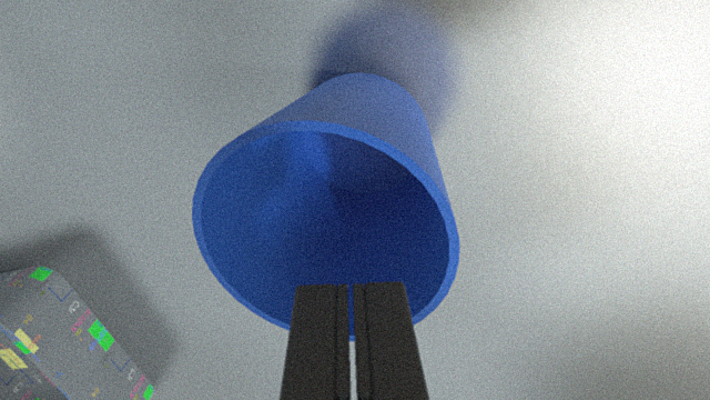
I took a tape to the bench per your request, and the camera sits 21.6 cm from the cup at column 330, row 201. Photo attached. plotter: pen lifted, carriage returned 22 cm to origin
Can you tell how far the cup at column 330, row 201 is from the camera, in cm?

21.6 cm.

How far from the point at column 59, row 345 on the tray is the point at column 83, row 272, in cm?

Approximately 4.4 cm.

